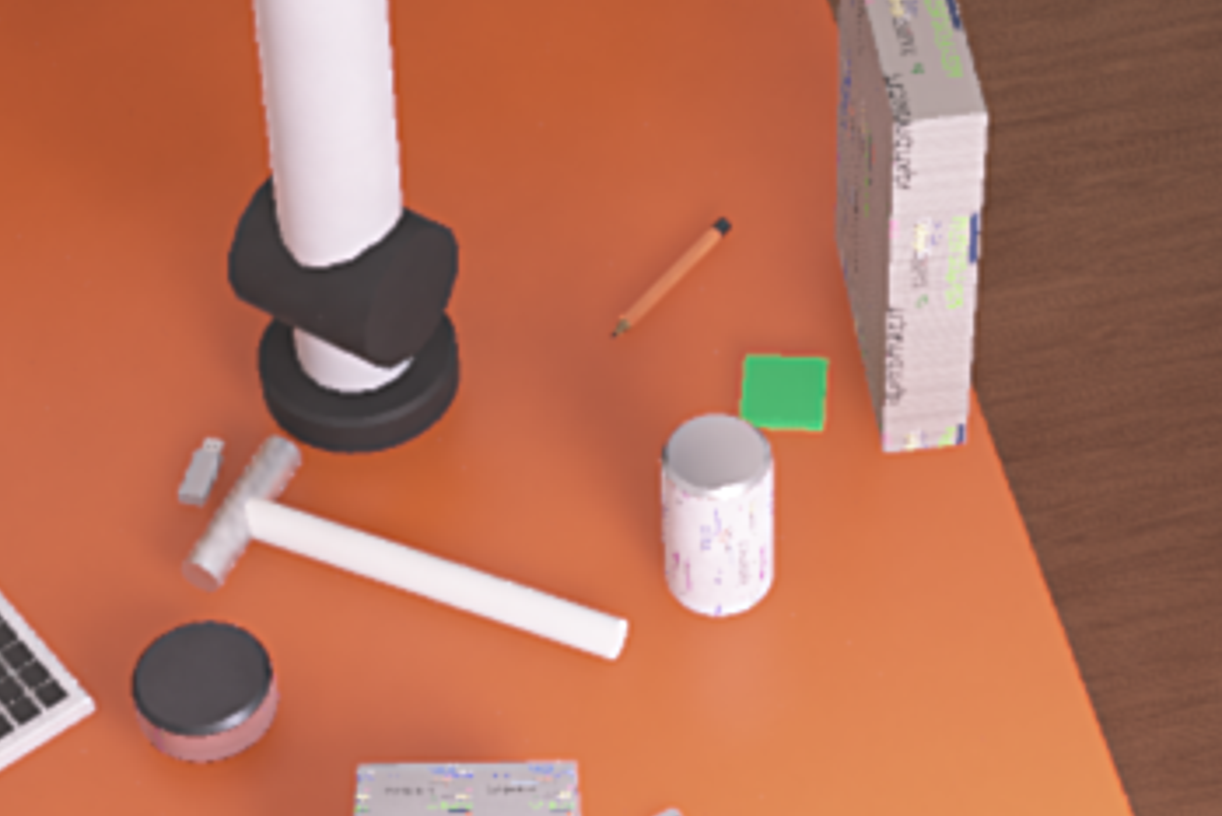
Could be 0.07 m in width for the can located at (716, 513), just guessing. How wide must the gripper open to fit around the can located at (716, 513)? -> 0.06 m.
